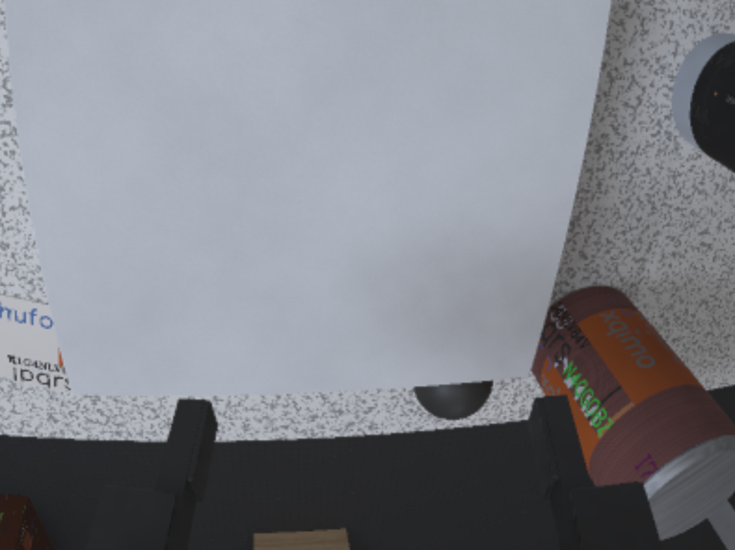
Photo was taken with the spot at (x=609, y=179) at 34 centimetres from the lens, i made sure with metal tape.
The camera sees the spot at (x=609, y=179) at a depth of 34 centimetres.
